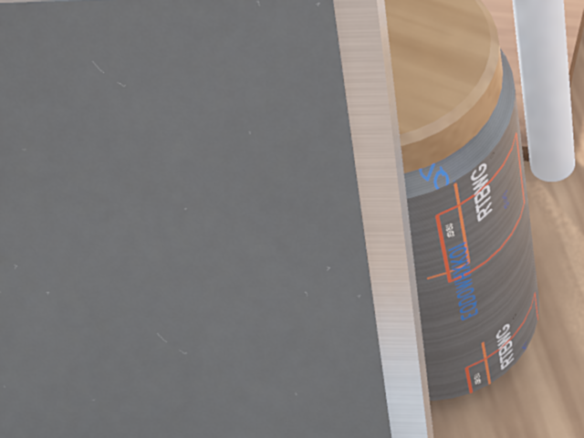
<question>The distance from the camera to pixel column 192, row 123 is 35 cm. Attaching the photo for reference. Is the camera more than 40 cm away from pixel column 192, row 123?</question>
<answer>no</answer>
